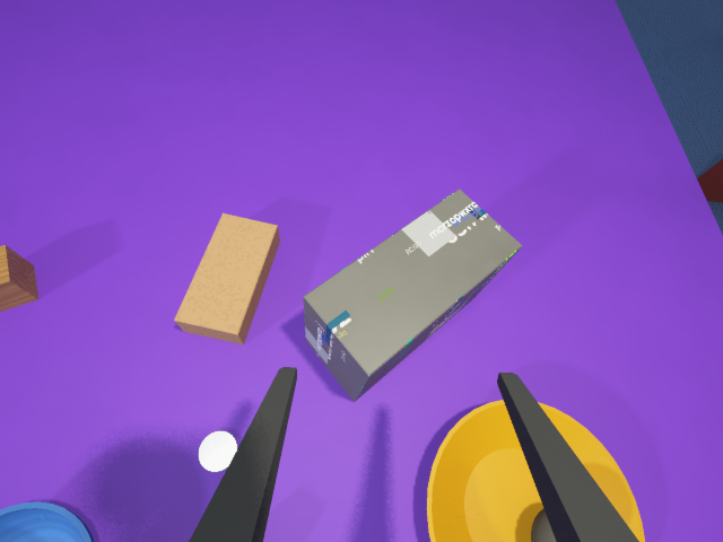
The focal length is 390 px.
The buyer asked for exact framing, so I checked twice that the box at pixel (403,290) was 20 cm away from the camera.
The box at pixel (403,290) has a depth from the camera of 20 cm.
